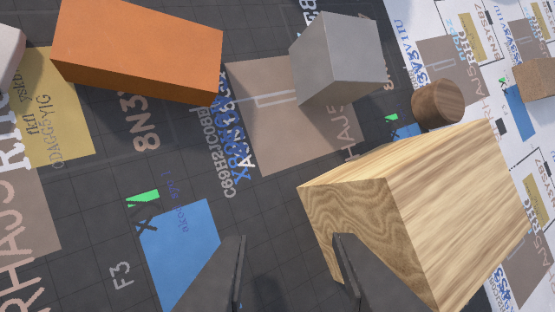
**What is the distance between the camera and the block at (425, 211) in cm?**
11 centimetres

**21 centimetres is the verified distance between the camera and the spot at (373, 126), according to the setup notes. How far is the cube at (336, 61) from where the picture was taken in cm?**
14.8 centimetres

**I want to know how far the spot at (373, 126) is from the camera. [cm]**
21 centimetres

